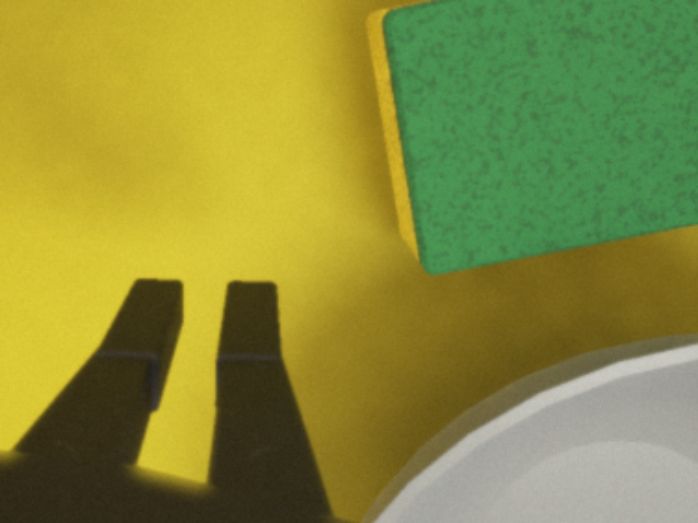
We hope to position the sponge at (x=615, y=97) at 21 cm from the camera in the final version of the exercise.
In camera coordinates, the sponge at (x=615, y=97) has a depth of 15 cm.
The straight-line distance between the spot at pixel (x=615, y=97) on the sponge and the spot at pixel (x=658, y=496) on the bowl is 12 cm.
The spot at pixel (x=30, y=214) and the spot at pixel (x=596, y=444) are 16 cm apart.
